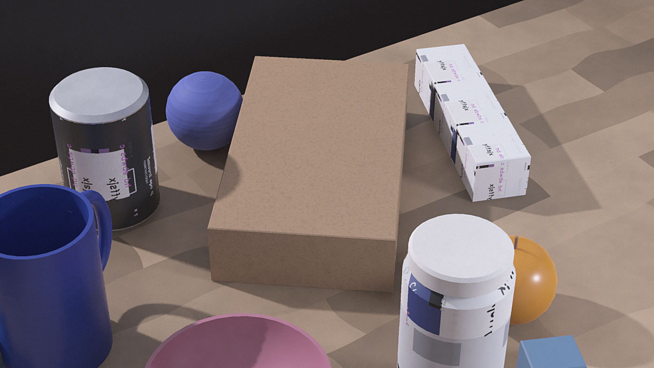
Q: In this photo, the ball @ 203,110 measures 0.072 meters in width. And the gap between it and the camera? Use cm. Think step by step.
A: Actual size = 7.2 cm (as stated)
Opposite edges: (167, 100), (237, 119)
Size in pixels = √((237 - 167)² + (119 - 100)²) = 73 px
Focal length ≈ 1170 px
Depth = focal length · actual size / size in pixels = 1170 · 7.2 / 73 = 115.4 cm
